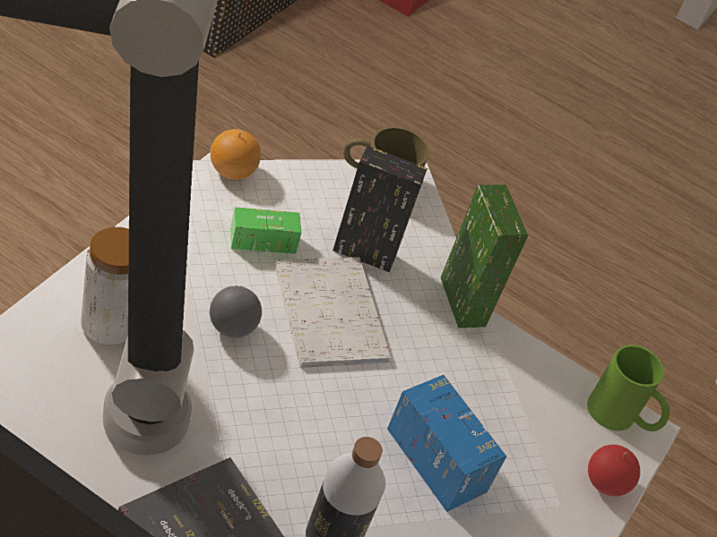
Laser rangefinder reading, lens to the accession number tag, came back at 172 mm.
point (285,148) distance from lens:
3219 mm
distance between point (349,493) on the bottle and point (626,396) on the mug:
452 mm
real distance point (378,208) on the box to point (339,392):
258 mm
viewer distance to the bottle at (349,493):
1272 mm
